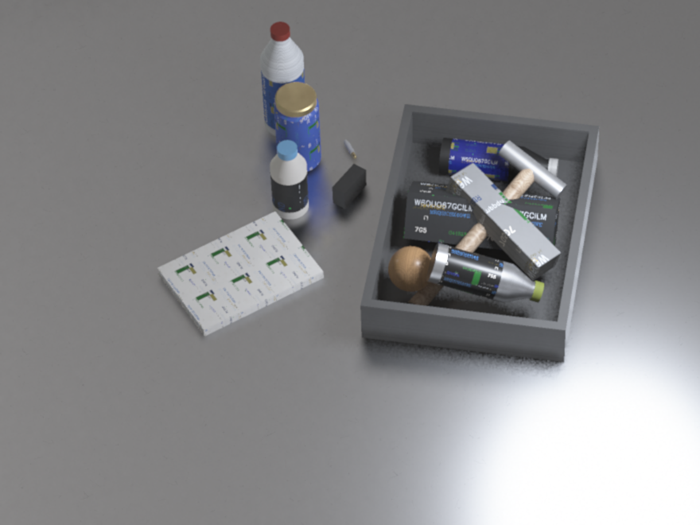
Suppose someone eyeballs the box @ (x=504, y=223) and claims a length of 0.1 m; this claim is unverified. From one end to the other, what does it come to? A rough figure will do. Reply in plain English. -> Estimated 0.2 m.
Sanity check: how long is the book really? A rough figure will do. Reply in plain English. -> 0.2 m end to end.
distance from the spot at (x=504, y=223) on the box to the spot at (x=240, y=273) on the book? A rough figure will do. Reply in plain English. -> Looks like 0.4 m.
